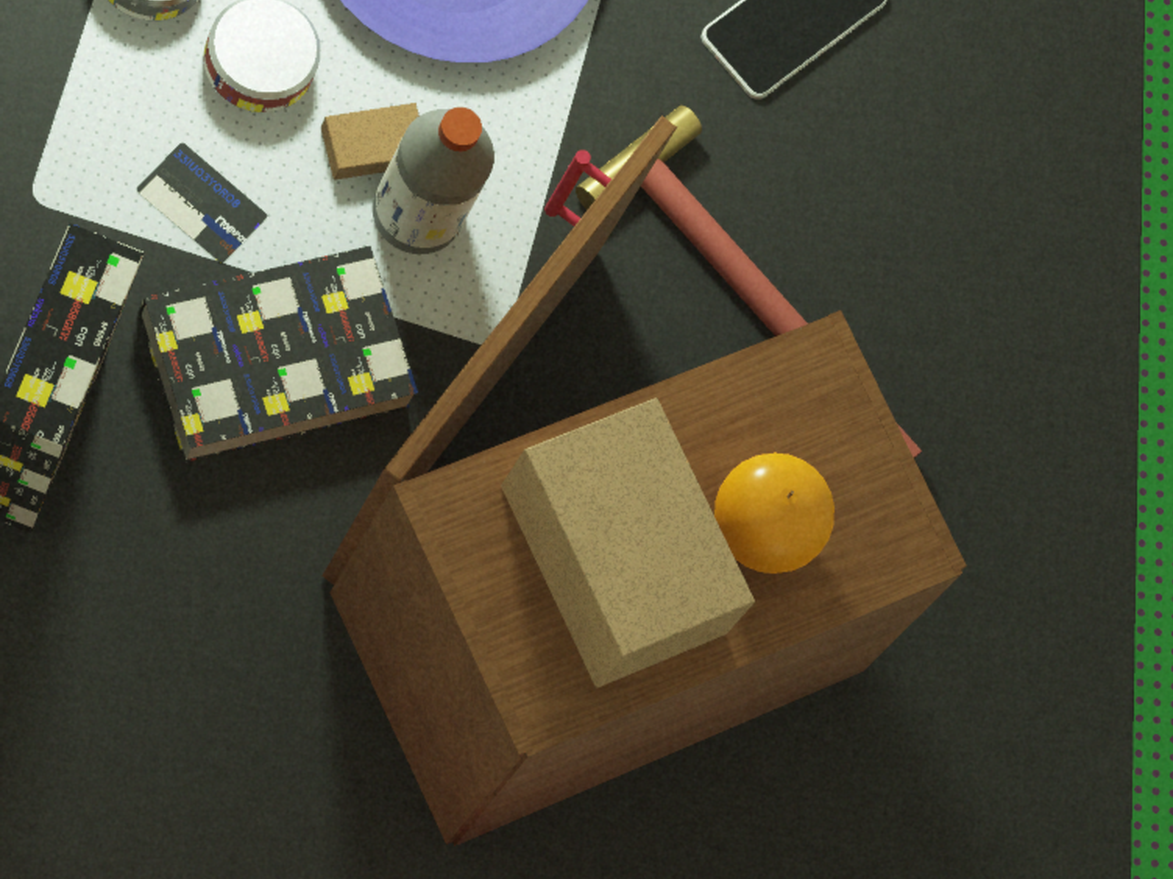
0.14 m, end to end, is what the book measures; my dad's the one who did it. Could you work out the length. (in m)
0.14 m
